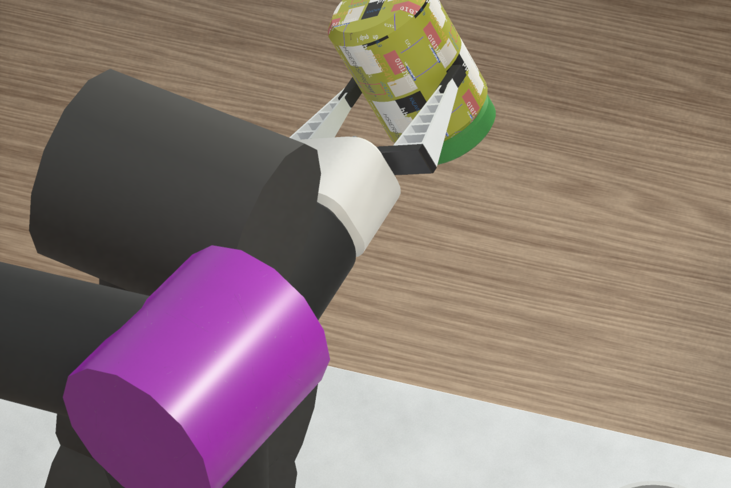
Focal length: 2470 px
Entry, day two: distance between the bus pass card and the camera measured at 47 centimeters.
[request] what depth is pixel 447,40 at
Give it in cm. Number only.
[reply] 150.7
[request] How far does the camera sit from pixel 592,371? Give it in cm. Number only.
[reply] 268.9
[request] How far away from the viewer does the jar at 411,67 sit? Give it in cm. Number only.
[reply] 149.6
